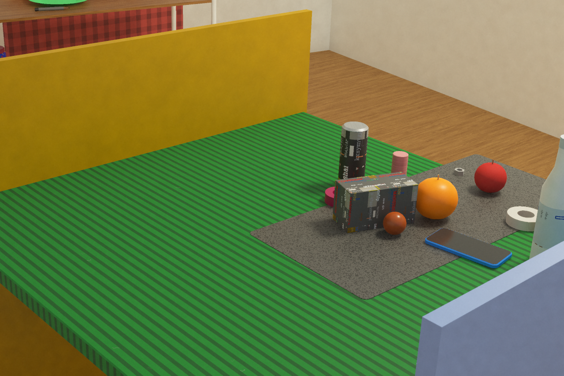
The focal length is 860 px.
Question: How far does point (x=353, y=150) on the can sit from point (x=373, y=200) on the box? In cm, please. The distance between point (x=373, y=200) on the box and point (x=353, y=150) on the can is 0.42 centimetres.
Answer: I think there's been a mix-up: it looks like 17.3 centimetres, not 0.42 centimetres.

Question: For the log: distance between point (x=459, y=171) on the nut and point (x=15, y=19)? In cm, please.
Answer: Straight line: 150.8 centimetres.

